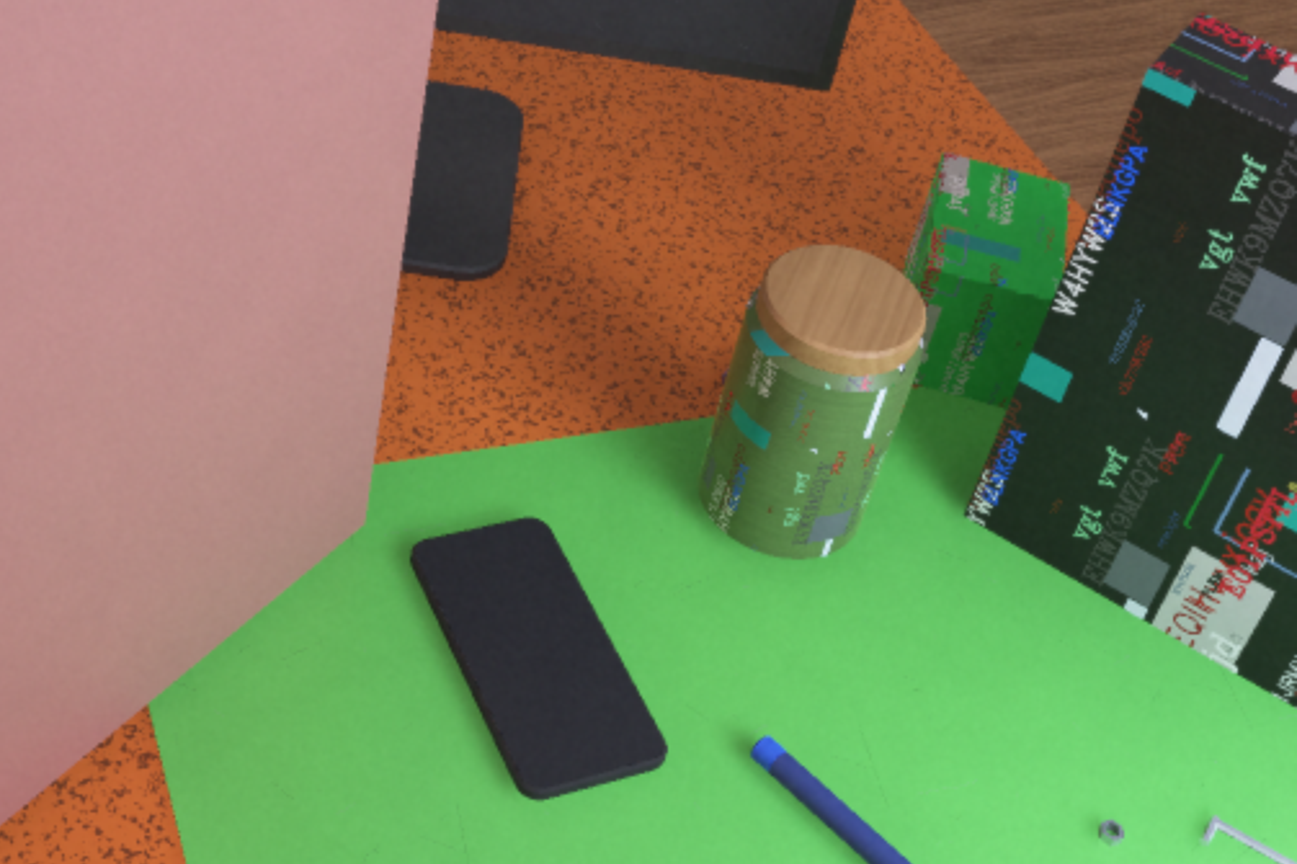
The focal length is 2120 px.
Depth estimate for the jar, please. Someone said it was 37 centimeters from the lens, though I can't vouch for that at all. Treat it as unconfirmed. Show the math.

Actual size ≈ 8.0 cm
Edge pixels: (727, 373), (893, 429)
Size in pixels = √((893 - 727)² + (429 - 373)²) = 175 px
Depth = focal length · actual size / size in pixels = 2120 · 8.0 / 175 = 96.9 cm
